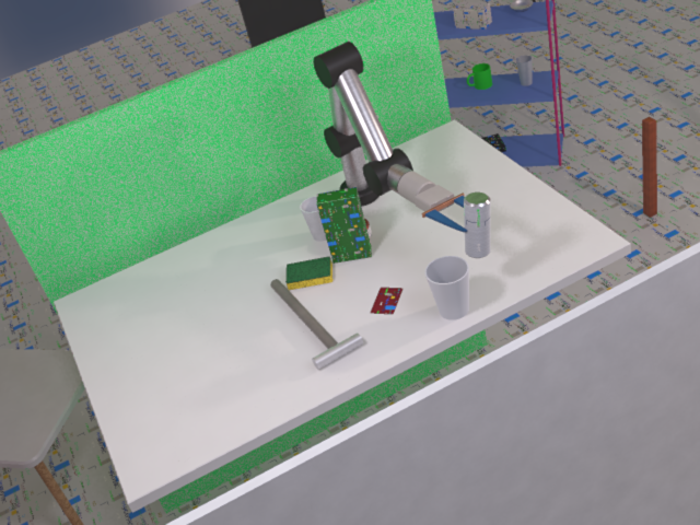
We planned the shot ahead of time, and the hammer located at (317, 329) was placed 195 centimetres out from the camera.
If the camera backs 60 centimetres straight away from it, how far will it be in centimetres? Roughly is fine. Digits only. 255
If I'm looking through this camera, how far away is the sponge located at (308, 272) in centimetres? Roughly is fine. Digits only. 211
